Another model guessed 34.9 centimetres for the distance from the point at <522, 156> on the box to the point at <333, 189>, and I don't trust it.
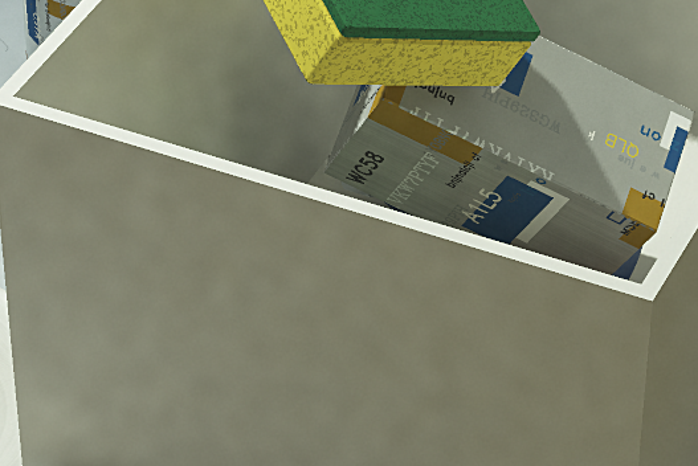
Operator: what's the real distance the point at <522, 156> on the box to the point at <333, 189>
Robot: Approximately 19.2 centimetres.
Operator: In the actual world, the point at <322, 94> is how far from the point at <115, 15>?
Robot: They're about 24.4 centimetres apart.
